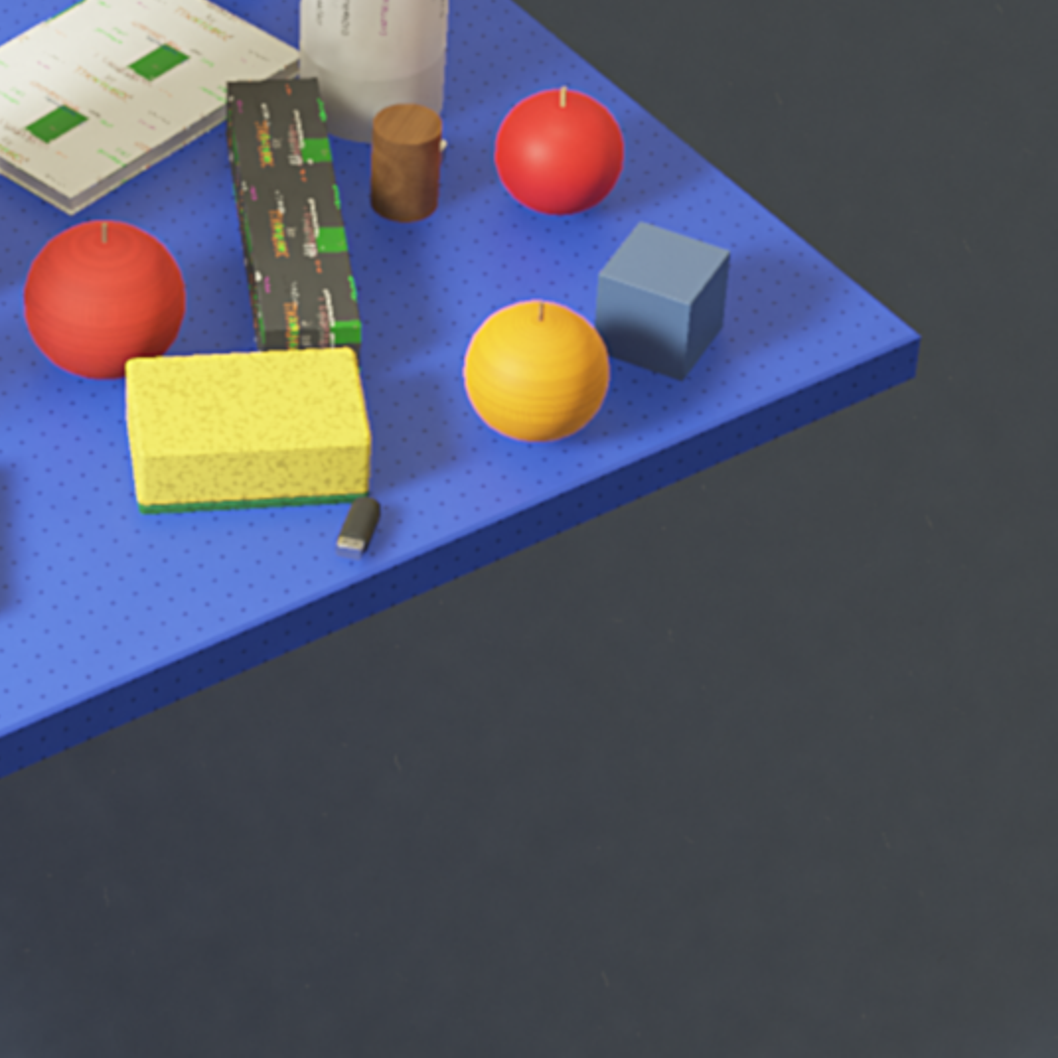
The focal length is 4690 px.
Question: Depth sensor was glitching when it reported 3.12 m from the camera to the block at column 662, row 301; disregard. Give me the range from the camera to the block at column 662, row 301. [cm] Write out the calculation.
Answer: Real size ≈ 6.5 cm
Edge pixels: (599, 280), (721, 321)
Apparent size = √((721 − 599)² + (321 − 280)²) = 129 px
Depth = focal length × real size ÷ apparent size = 4690 × 6.5 ÷ 129 = 236.3 cm
